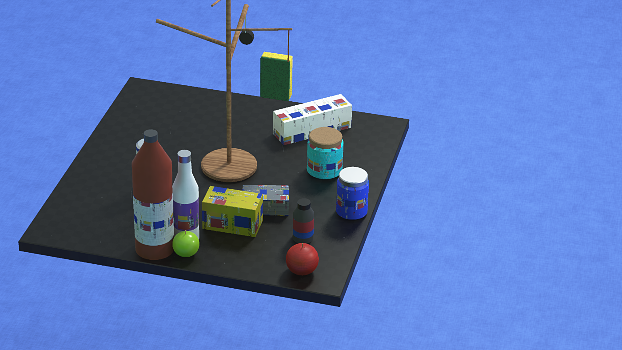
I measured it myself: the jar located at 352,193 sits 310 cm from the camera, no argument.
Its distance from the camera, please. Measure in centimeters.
310 cm.
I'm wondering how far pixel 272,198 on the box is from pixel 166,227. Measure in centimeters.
~24 cm.
